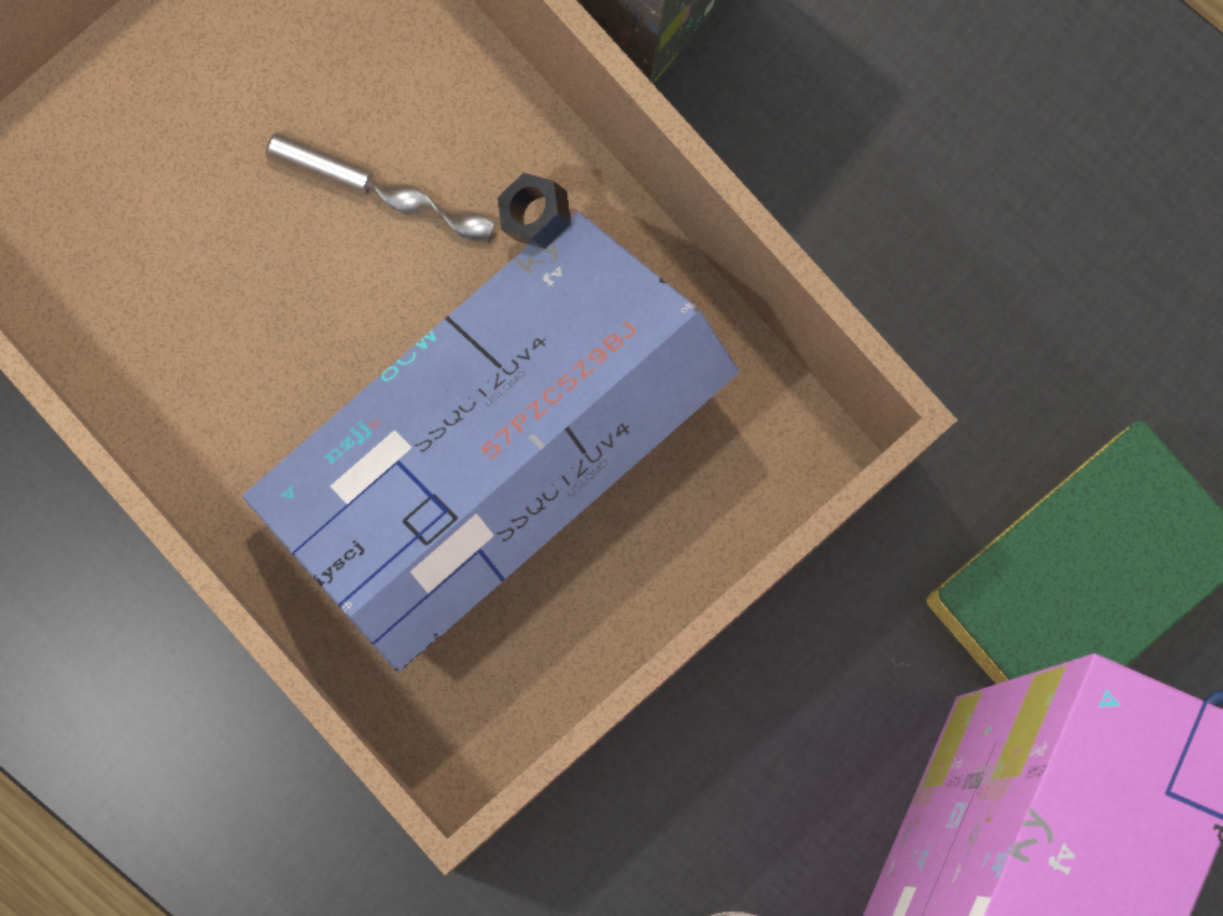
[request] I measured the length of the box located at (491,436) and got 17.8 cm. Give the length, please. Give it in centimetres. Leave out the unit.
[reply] 17.8
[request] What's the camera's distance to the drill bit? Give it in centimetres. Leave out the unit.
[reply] 124.8
